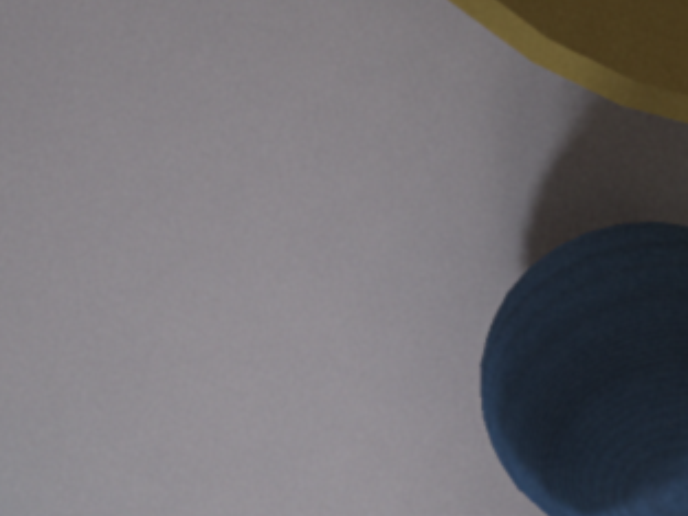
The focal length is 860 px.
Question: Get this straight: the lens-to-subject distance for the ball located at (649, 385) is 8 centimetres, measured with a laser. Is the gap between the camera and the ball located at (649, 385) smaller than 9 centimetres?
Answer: yes

